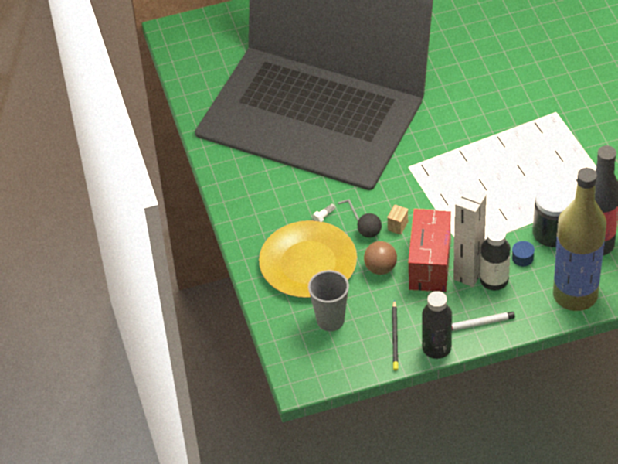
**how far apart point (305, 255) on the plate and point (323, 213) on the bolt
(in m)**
about 0.09 metres

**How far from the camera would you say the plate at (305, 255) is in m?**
about 3.31 metres

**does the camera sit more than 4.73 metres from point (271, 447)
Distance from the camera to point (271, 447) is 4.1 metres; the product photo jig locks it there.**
nope

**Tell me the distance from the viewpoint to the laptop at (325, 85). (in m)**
about 3.59 metres

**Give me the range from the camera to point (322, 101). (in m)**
about 3.56 metres

